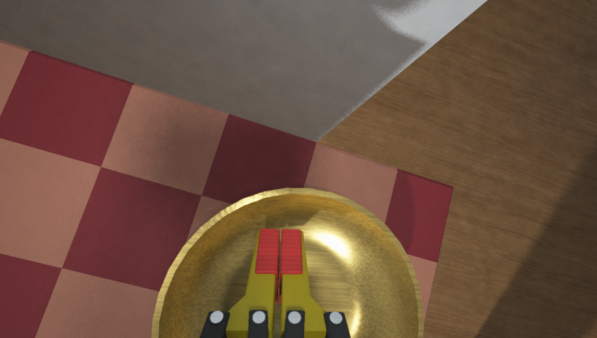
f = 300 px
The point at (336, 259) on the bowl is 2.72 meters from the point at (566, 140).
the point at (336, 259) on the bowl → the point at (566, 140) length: 2.72 meters
